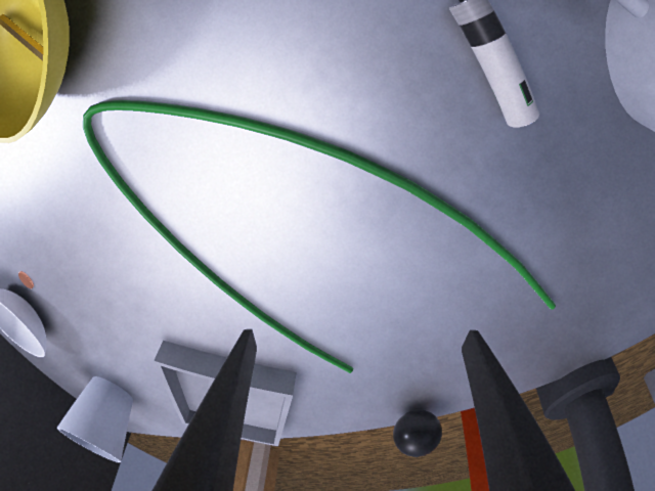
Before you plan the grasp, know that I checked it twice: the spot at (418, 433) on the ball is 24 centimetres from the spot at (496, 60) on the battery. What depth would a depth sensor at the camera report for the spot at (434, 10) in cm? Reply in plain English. In camera coordinates, the spot at (434, 10) has a depth of 8.3 centimetres.
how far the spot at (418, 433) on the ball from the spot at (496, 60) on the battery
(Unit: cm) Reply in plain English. Taking depth into account, the spot at (418, 433) on the ball and the spot at (496, 60) on the battery are 24 centimetres apart.
